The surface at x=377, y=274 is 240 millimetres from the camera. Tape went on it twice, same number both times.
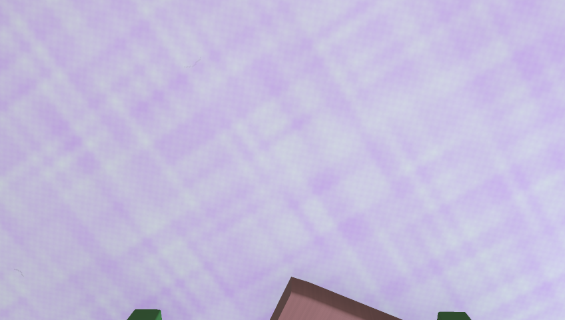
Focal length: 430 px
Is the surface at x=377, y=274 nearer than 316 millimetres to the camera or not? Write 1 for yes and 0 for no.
1
